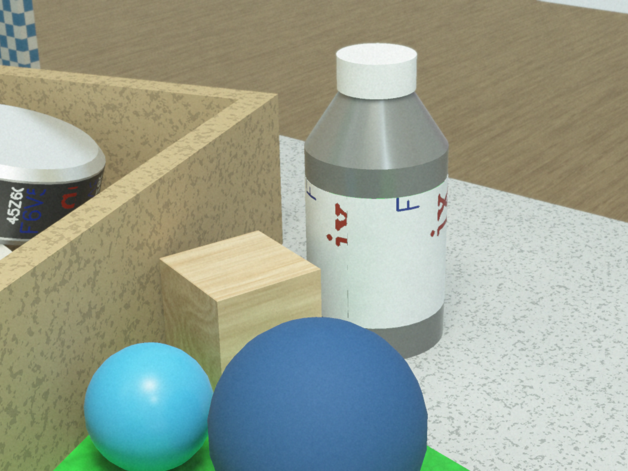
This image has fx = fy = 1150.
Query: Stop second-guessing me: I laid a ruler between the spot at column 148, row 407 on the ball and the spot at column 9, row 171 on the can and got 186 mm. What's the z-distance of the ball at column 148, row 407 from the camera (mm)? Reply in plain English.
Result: The depth is 444 mm.
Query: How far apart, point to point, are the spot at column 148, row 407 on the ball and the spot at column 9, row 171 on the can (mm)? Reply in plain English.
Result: Based on your figure, 186 mm.
